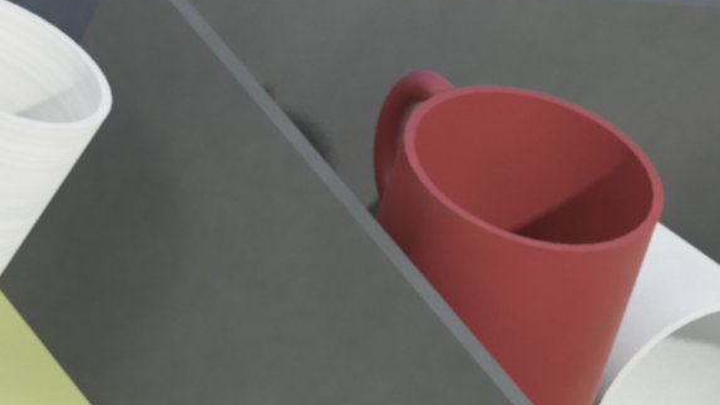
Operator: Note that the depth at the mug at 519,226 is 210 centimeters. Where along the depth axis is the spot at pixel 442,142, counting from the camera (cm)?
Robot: 207 centimeters
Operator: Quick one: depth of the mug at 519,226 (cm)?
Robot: 210 centimeters
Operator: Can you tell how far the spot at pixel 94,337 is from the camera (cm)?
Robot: 211 centimeters
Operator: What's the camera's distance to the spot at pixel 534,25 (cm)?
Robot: 222 centimeters
